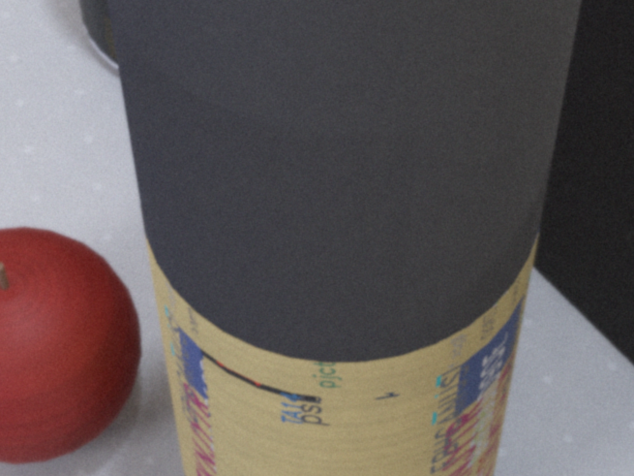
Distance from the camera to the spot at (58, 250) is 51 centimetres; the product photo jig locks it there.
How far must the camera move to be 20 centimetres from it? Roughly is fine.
31 centimetres
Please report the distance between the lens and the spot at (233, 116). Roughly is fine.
Approx. 30 centimetres
